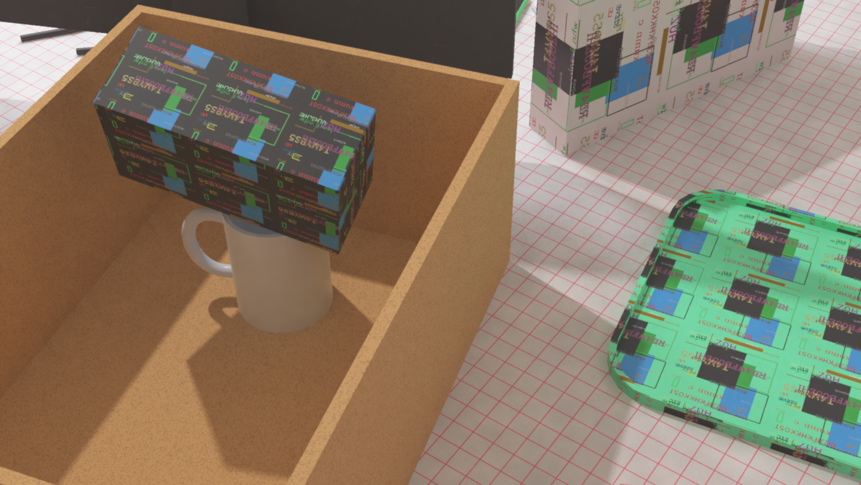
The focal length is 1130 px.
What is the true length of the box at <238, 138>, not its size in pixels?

7.2 in

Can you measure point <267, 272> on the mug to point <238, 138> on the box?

5 in

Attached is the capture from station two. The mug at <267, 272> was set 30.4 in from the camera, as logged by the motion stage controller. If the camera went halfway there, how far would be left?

15.2 in

